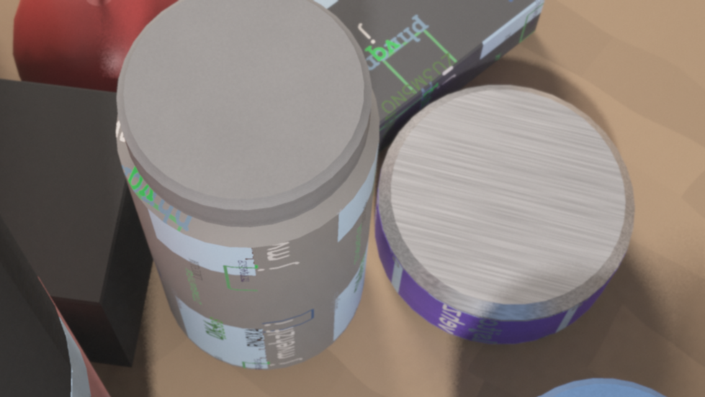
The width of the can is 3.3in.
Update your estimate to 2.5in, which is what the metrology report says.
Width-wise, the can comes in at 2.5in.
